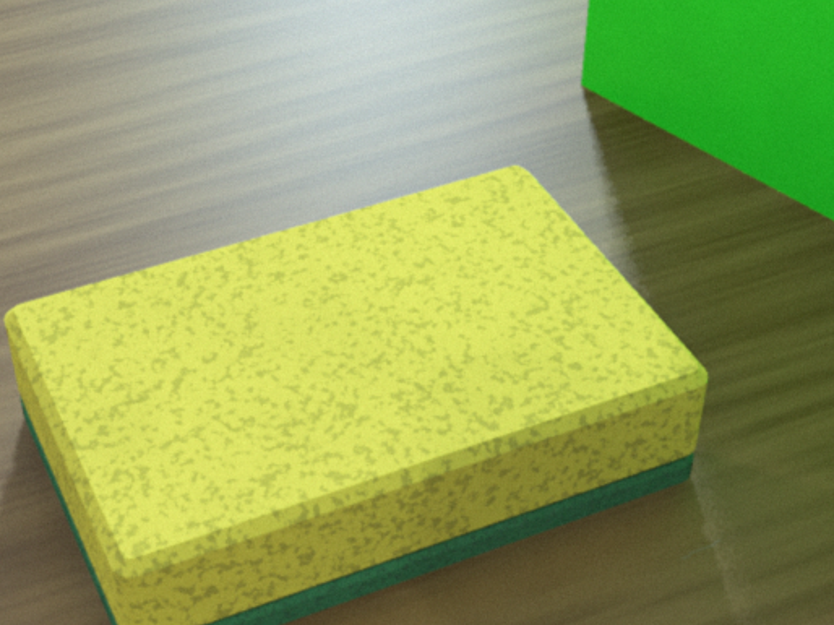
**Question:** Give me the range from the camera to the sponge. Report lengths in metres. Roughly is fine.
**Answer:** The camera sees the sponge at a depth of 0.28 metres.

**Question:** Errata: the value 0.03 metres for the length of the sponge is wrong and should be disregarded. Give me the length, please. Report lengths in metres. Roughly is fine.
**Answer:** The span of the sponge along its longest direction is 0.11 metres.

